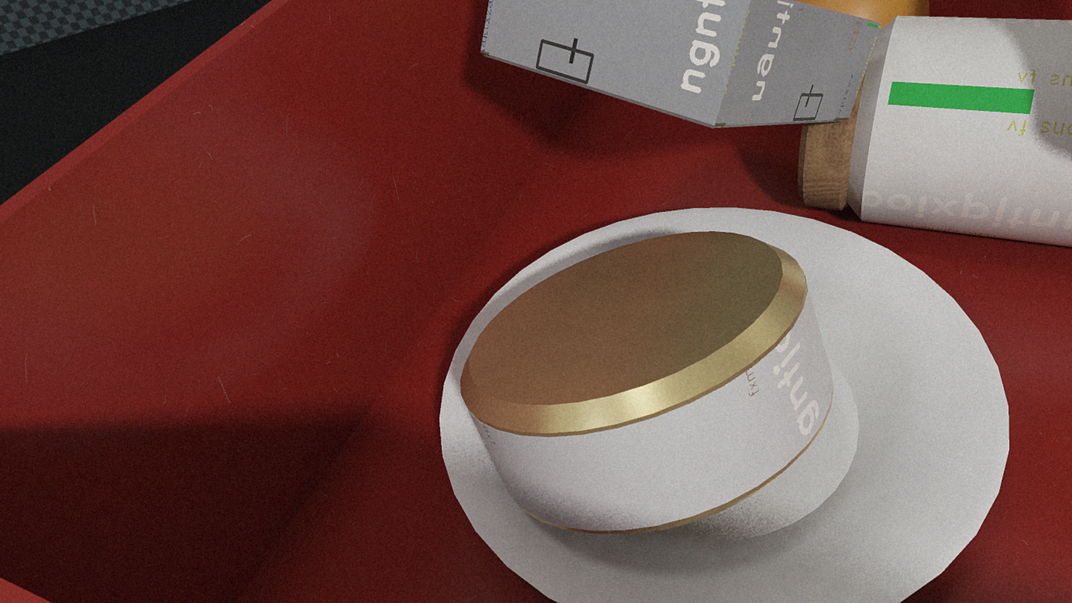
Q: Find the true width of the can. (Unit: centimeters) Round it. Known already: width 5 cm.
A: 5
